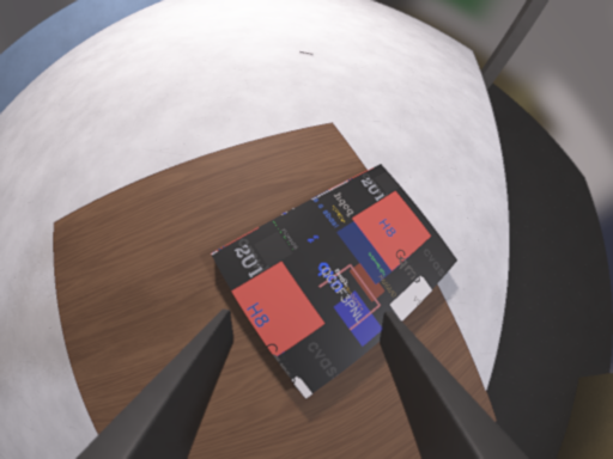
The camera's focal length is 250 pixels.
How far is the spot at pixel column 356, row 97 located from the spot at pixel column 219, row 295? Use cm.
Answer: Roughly 30.6 cm.
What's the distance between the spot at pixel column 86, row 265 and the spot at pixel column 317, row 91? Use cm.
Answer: Roughly 34.1 cm.
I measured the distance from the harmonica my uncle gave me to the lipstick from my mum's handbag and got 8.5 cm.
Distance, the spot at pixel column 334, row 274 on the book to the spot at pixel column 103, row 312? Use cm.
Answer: Roughly 19.7 cm.
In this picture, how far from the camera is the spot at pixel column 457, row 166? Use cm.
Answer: Roughly 29 cm.
